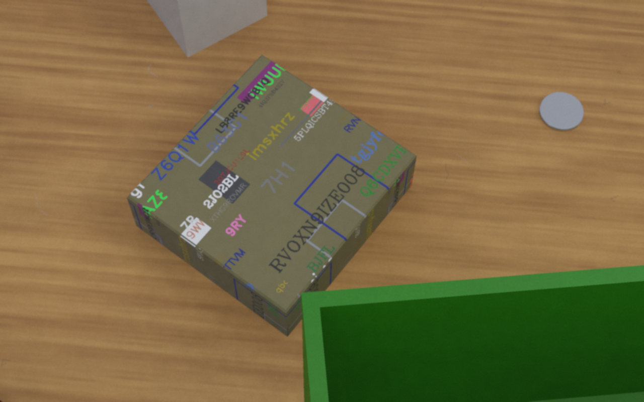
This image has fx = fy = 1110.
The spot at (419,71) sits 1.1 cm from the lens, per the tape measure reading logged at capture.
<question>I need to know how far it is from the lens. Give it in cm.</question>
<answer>1.1 cm can't be right. It looks like about 48.5 cm.</answer>
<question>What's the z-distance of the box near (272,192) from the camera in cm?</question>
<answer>42.7 cm</answer>
